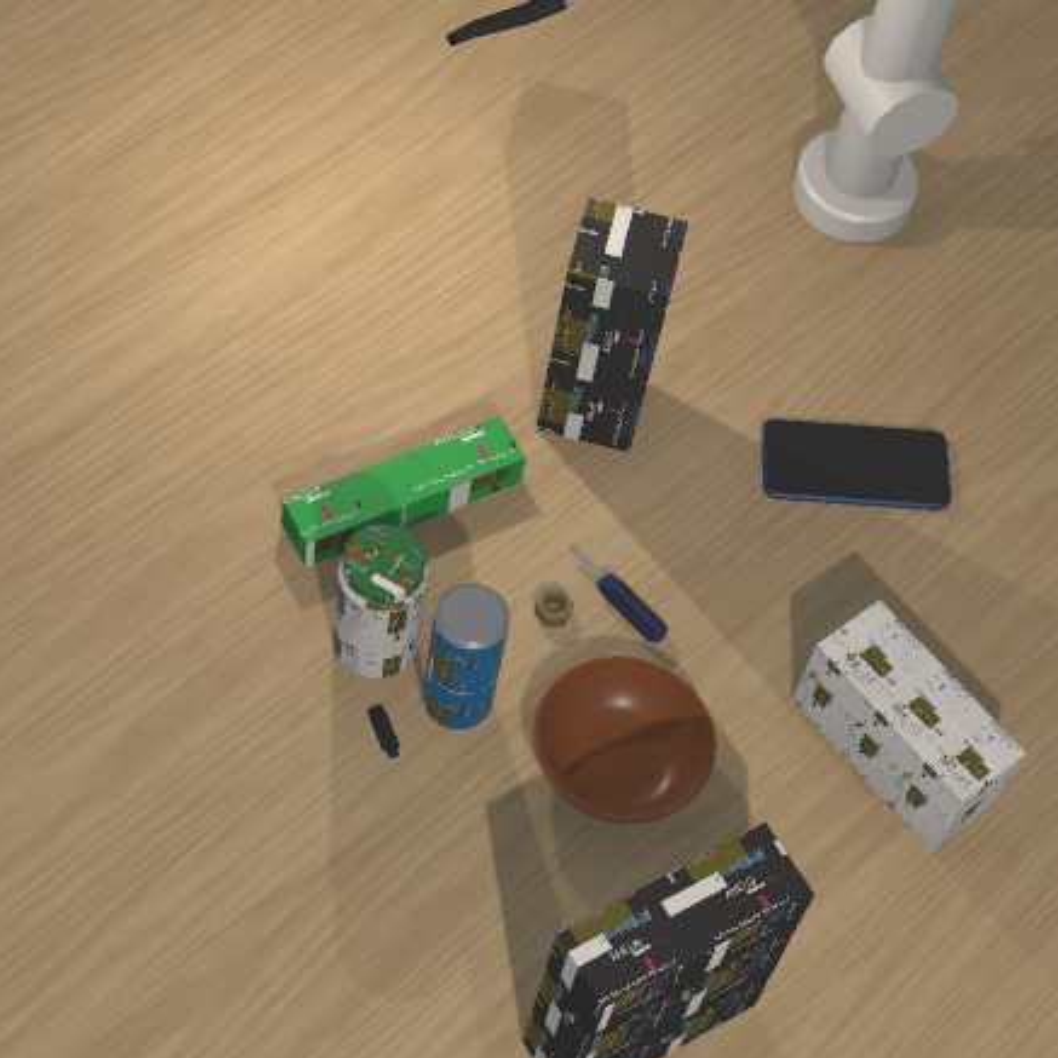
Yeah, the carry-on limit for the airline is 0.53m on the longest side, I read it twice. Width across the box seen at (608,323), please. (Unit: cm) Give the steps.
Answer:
Distance from the camera ~ 182.3 cm
Edges: (559, 312), (658, 337)
Size in the image = sqrt((658 - 559)**2 + (337 - 312)**2) = 102 px
Focal length ~ 2460 px
Physical size = distance from the camera * size in the image / focal length = 182.3 * 102 / 2460 = 7.6 cm
